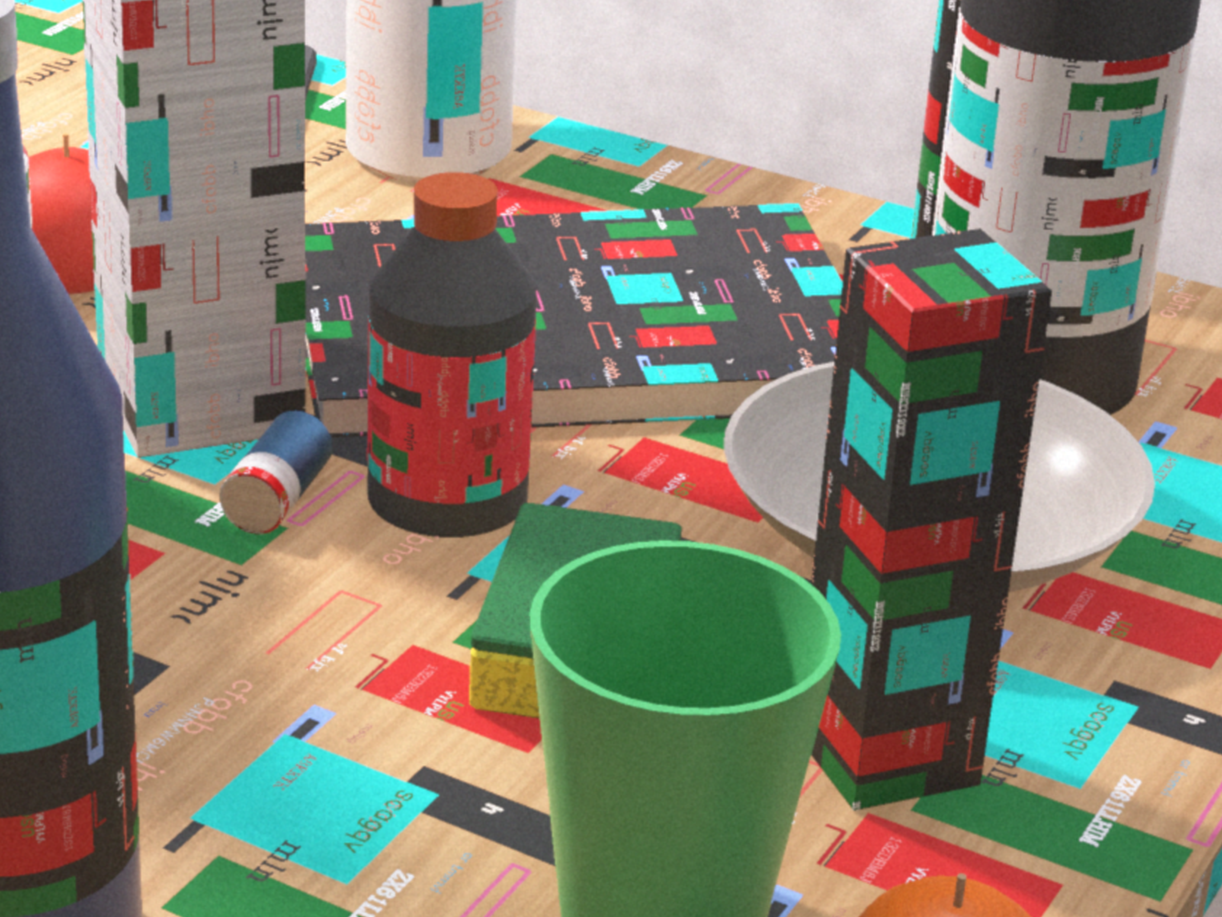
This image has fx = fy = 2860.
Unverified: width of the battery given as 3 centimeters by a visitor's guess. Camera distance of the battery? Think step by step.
Real size: about 2.6 cm
Endpoints: (249, 450), (303, 494)
Size in the image = sqrt((303 - 249)^2 + (494 - 450)^2) = 70 px
Distance from the camera = focal length * real size / size in the image = 2860 * 2.6 / 70 = 106.2 cm
